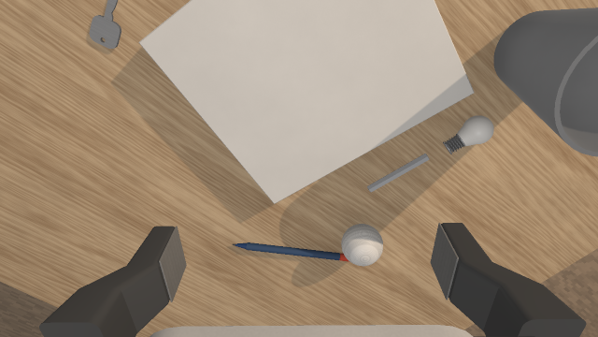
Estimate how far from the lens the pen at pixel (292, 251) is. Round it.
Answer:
~39cm.
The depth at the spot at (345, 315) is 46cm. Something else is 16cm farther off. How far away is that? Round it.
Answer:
62cm.
